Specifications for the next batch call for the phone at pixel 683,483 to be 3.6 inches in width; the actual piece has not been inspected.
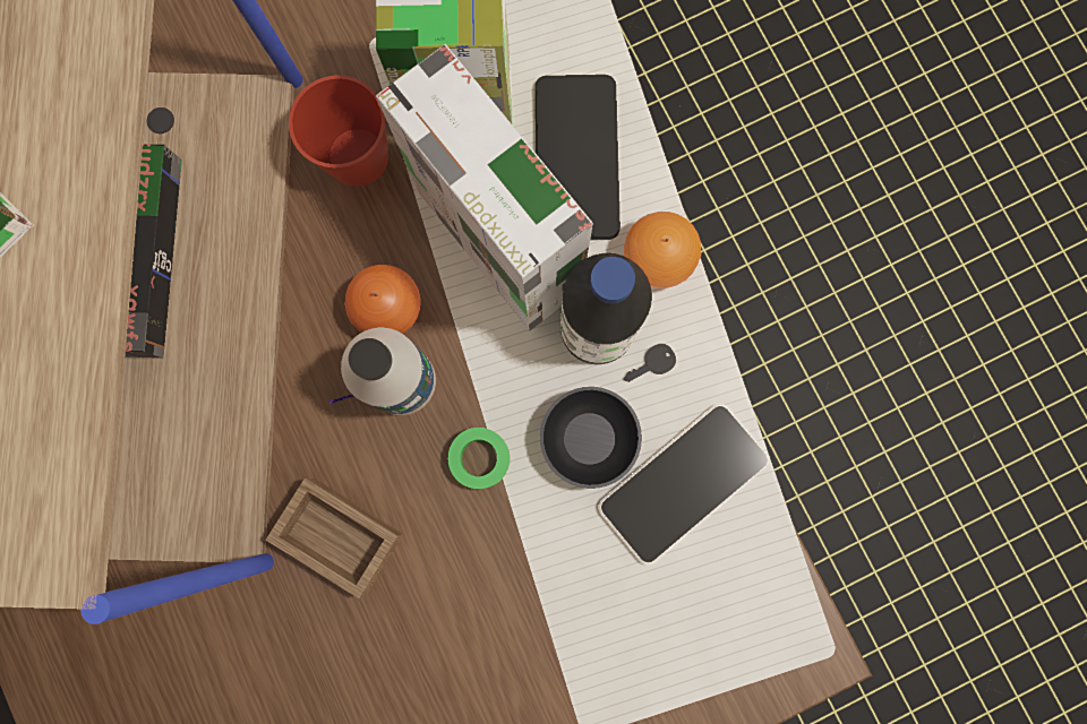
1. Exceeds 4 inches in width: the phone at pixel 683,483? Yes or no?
no
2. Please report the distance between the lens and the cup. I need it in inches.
about 33.7 inches
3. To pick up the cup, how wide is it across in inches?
about 3.4 inches
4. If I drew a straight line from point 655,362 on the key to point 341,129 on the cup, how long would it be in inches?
about 14 inches
